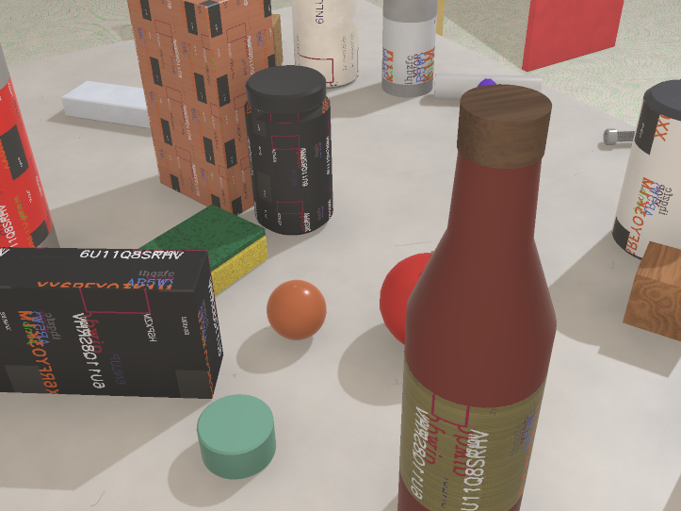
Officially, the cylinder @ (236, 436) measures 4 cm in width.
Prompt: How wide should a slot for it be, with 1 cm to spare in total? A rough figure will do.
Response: 5 cm

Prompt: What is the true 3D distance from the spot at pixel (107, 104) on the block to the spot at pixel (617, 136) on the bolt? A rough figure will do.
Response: approx. 50 cm

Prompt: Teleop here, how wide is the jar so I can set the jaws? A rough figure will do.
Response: approx. 6 cm

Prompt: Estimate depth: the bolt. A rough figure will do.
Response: approx. 67 cm

